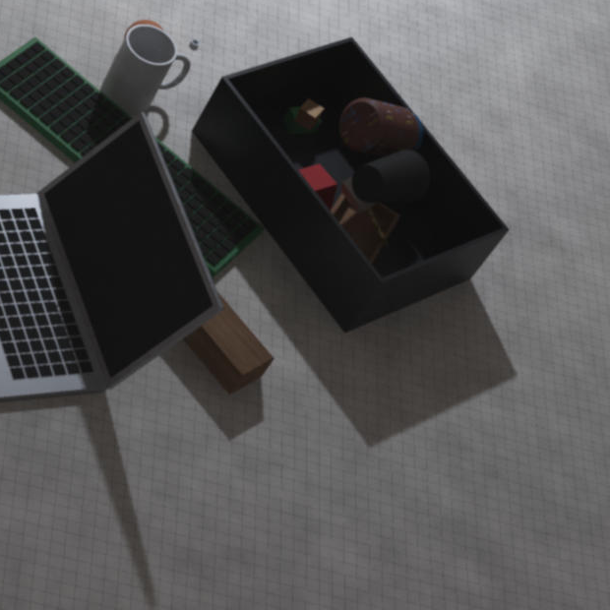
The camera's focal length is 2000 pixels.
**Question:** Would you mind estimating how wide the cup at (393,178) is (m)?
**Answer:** 0.07 m, roughly.

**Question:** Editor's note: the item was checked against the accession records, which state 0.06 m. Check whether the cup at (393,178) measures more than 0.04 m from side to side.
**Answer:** yes

